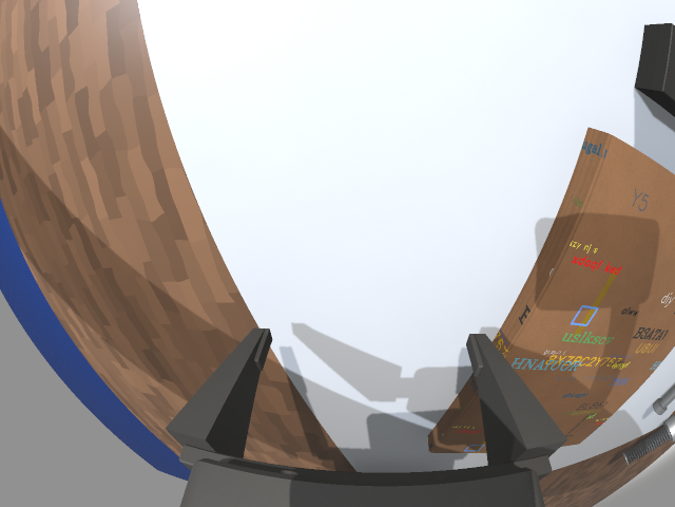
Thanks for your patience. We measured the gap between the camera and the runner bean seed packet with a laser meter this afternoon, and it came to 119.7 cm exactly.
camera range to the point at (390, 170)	9.4 cm
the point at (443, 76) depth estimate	7.7 cm
